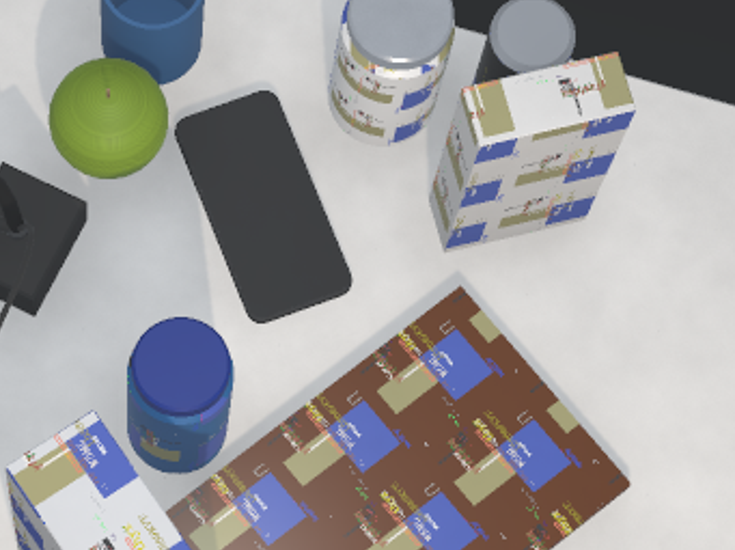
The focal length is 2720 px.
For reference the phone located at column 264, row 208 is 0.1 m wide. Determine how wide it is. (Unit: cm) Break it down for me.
True size ≈ 10.0 cm (given)
There's nothing to calculate: the width is 10.0 cm.
